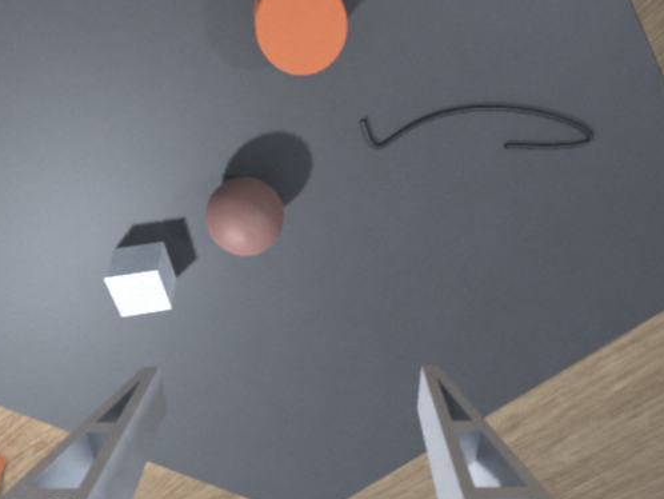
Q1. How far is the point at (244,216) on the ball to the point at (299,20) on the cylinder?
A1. Around 5.8 inches

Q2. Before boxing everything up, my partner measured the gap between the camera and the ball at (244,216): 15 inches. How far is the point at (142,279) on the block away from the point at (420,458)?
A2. Around 70 inches

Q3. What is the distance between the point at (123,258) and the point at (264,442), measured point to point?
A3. Around 13.8 inches

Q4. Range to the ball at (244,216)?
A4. 15 inches

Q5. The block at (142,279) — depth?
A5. Around 16.6 inches

